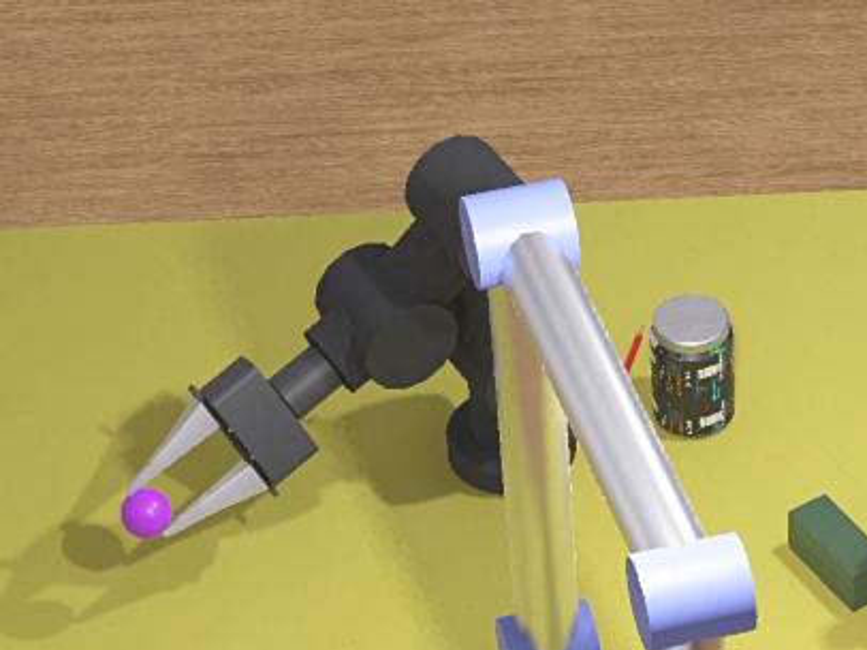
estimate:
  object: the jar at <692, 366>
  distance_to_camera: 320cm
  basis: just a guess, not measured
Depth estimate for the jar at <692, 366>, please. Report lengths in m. 3.58 m.
